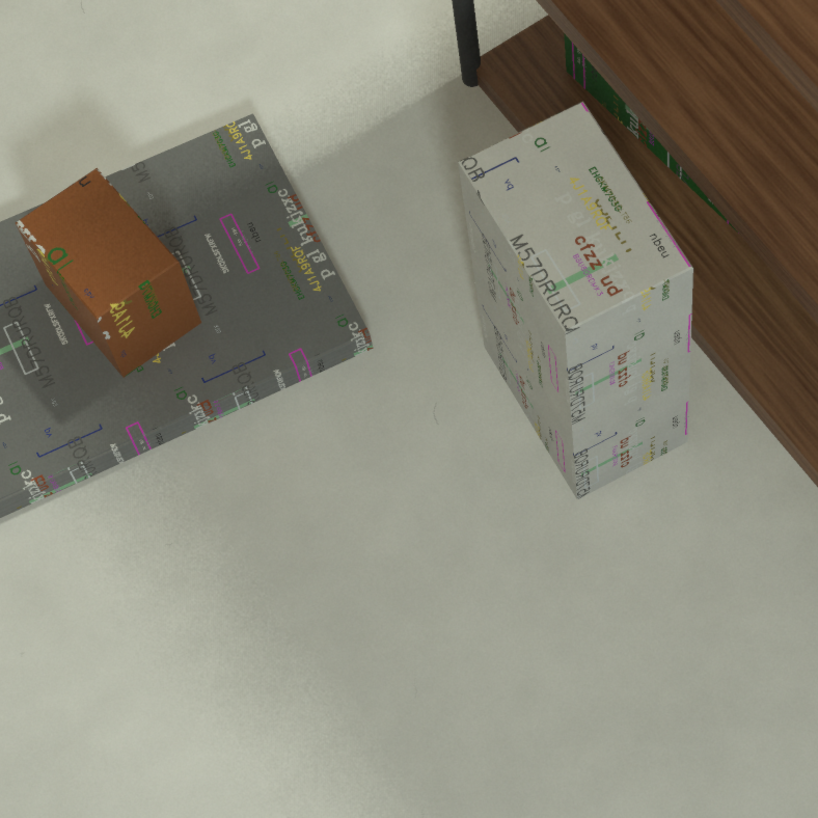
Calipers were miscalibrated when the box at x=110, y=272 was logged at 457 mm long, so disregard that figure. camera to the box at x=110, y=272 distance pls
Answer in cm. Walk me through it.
True size ≈ 9.1 cm
Opposite edges: (49, 199), (170, 343)
Size in the image = √((170 − 49)² + (343 − 199)²) = 188 px
Focal length ≈ 2370 px
Depth = focal length × true size / size in the image = 2370 × 9.1 / 188 = 114.7 cm
